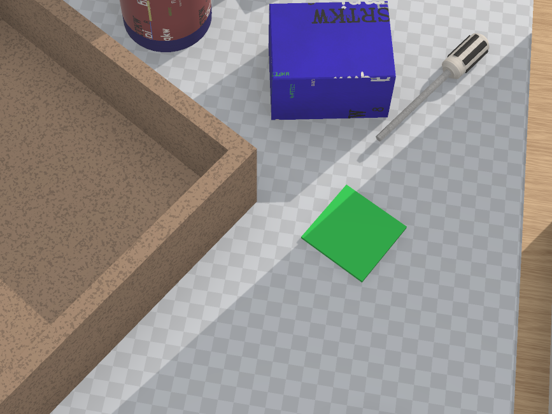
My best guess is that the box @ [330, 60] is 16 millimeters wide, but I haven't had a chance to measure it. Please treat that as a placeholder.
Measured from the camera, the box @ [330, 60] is 742 millimeters away.
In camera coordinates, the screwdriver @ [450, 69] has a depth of 787 millimeters.
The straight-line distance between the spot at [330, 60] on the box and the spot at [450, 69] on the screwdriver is 101 millimeters.
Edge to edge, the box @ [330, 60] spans 85 millimeters.
